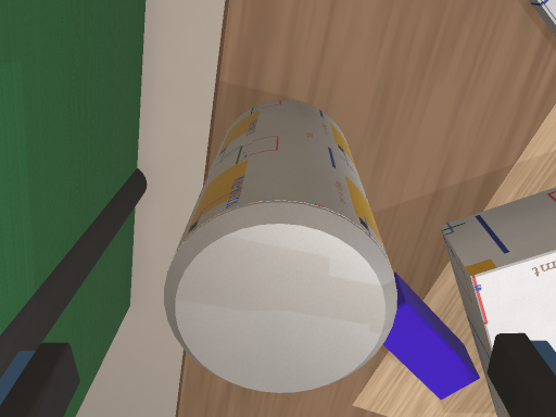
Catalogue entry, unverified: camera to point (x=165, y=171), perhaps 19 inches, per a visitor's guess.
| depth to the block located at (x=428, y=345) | 9.9 inches. |
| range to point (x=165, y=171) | 41.2 inches. |
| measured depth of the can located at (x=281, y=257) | 4.8 inches. |
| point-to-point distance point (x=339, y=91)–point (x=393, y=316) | 4.9 inches. |
